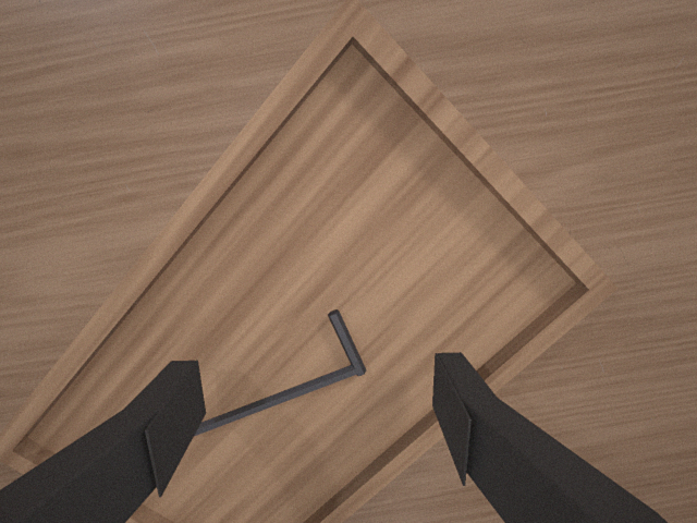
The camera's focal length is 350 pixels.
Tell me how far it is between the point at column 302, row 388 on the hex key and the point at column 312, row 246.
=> 0.059m
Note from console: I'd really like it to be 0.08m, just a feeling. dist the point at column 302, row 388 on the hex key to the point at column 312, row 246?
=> 0.059m
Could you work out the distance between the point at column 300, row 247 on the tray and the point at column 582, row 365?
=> 0.133m
